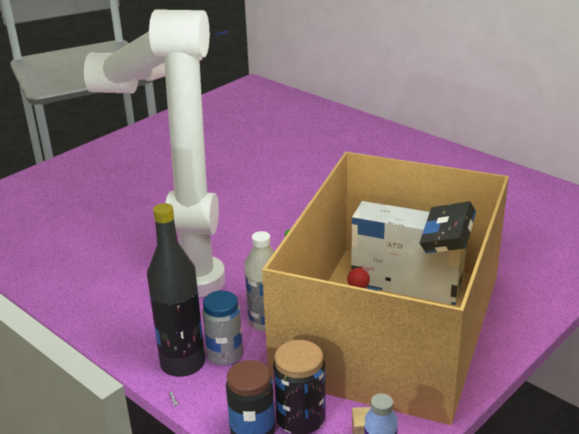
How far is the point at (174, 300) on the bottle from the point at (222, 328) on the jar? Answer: 0.1 metres
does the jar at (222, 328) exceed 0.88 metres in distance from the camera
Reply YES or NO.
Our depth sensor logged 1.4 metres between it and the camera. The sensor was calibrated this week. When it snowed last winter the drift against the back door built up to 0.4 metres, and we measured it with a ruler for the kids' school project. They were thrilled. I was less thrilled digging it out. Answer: YES
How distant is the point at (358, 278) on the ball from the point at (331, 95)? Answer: 0.98 metres
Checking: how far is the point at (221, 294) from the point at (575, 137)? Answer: 0.95 metres
